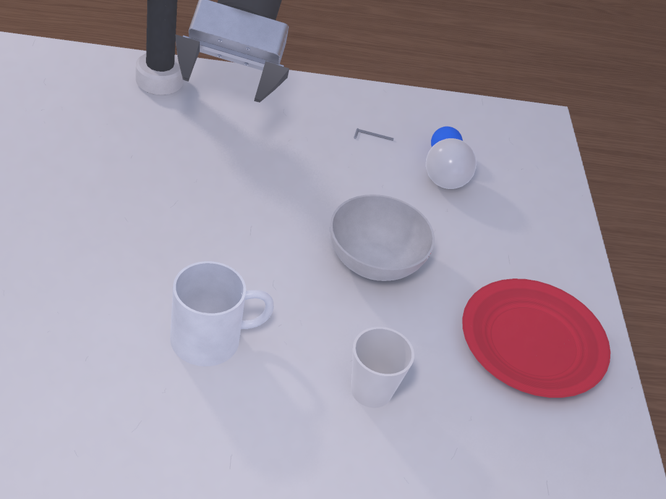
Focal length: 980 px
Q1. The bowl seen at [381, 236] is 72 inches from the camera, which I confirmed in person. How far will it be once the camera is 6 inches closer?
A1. 66 inches

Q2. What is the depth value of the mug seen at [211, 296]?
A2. about 63.4 inches

